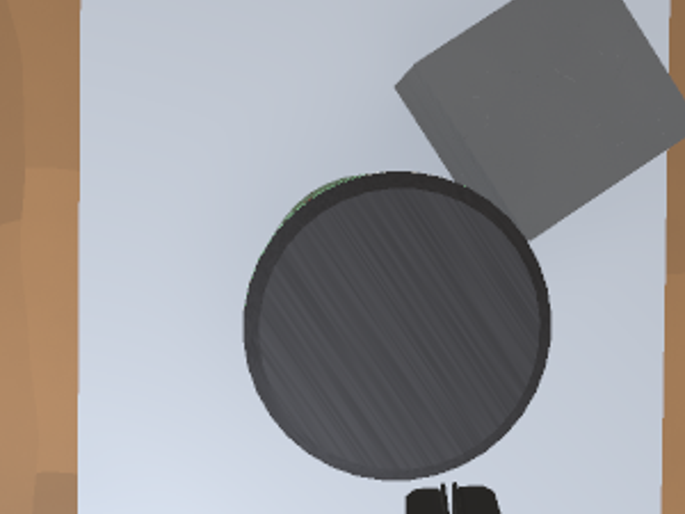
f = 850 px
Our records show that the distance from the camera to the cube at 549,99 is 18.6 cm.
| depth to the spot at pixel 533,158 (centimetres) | 18.7 |
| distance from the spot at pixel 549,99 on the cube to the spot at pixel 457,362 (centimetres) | 6.8 |
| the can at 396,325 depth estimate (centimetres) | 15.2 |
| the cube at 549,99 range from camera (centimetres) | 18.6 |
